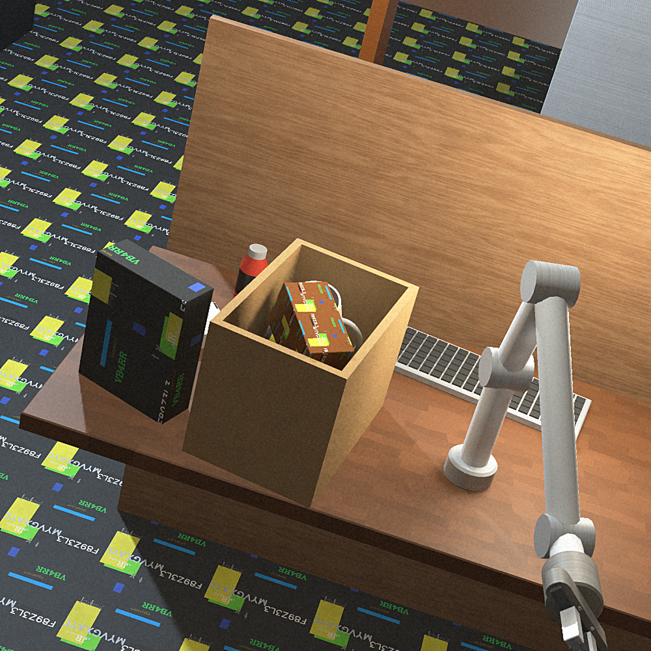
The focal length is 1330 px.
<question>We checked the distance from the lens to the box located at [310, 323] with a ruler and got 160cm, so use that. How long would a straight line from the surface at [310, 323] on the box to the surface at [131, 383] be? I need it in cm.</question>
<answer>28cm</answer>
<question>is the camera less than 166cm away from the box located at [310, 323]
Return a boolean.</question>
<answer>true</answer>
